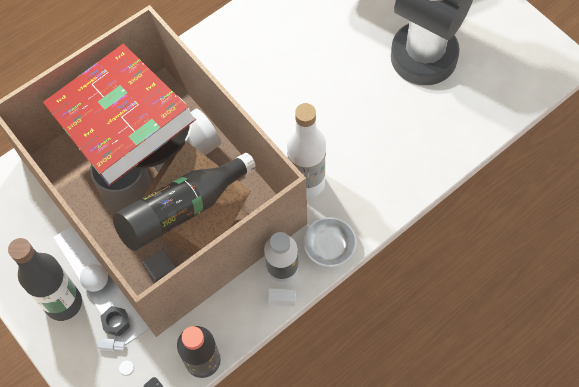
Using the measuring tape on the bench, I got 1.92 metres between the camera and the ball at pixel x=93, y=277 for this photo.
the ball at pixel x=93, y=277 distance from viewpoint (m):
1.92
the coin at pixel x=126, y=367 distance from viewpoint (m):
1.89
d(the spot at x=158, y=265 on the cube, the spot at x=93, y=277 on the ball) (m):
0.14
